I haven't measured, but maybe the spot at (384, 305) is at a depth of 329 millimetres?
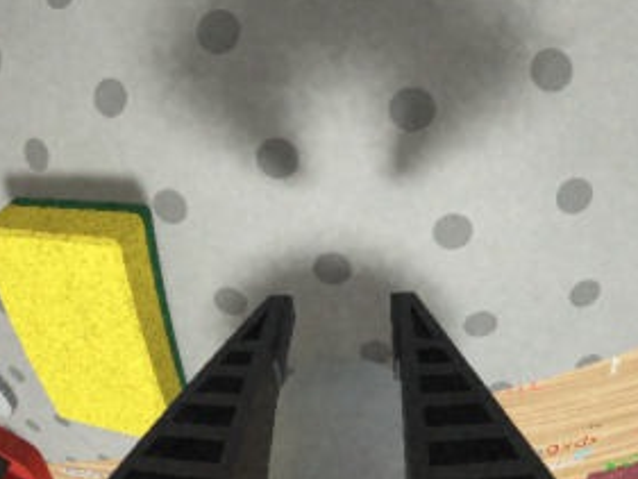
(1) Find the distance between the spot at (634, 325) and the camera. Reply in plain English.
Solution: 150 millimetres, roughly.
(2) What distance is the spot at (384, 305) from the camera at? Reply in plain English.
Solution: Roughly 160 millimetres from the viewpoint.
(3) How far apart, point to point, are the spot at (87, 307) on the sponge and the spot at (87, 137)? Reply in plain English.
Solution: That's roughly 60 millimetres.
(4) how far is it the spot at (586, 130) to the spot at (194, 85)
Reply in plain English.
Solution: roughly 123 millimetres
